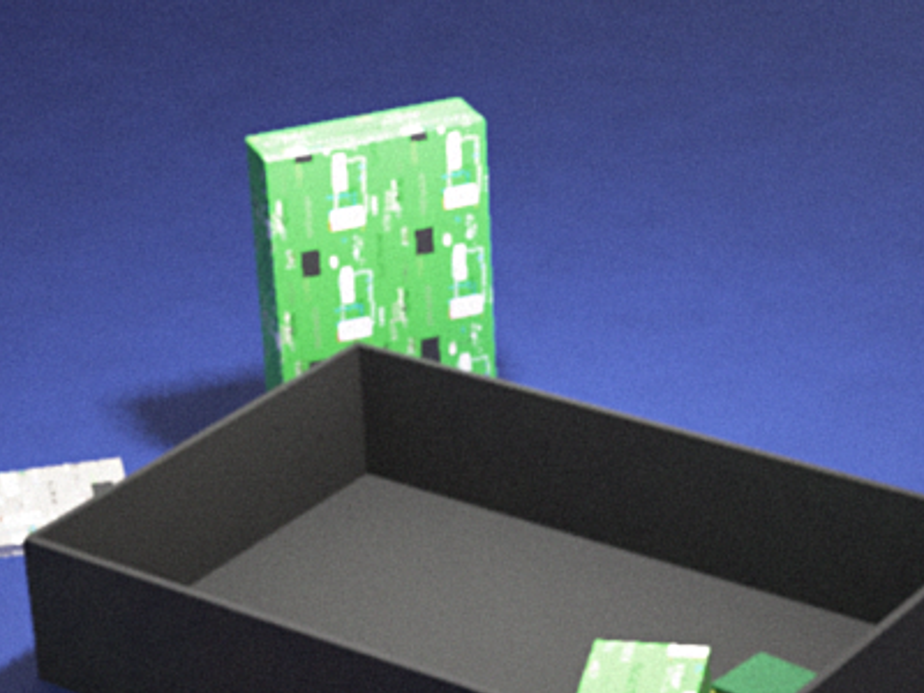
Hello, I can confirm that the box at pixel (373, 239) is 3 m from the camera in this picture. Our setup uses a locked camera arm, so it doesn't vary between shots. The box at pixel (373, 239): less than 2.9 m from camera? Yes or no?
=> No.
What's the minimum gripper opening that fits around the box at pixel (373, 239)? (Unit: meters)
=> 0.2 m wide.
